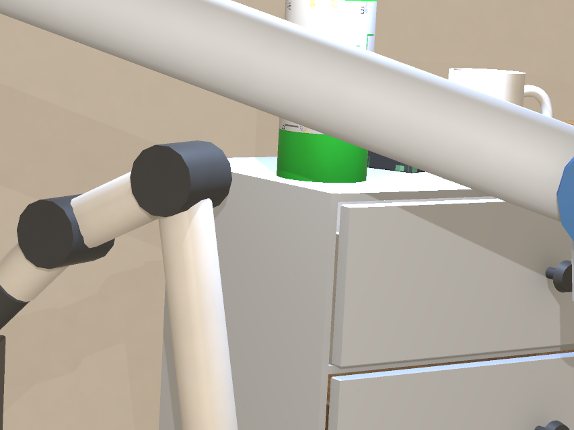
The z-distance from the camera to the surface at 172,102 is 14.8 ft.
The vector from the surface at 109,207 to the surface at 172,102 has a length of 9.8 ft.
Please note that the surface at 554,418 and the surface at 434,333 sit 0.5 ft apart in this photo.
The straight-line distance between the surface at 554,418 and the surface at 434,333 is 0.5 ft.
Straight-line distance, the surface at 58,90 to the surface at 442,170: 10 ft.
